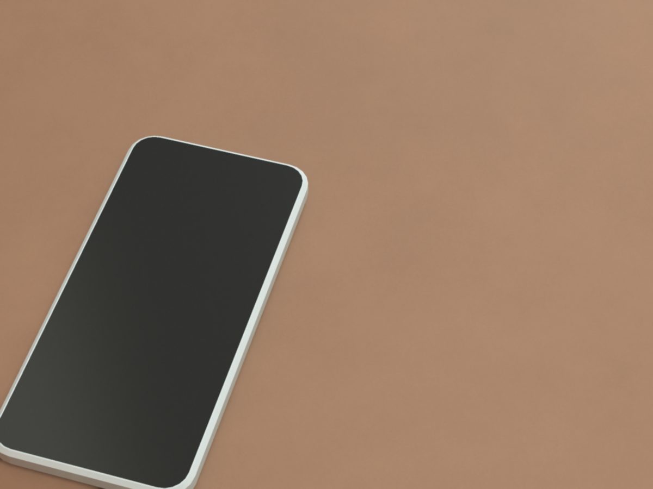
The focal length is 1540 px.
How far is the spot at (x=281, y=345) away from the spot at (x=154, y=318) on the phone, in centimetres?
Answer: 4.6 cm.
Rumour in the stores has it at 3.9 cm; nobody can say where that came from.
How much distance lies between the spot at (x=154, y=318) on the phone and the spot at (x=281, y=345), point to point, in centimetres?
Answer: 4.6 cm.
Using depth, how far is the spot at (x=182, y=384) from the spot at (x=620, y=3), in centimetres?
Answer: 26.5 cm.
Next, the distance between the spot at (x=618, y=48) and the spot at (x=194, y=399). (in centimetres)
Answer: 24.3 cm.
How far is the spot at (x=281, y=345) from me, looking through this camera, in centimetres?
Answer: 54.9 cm.
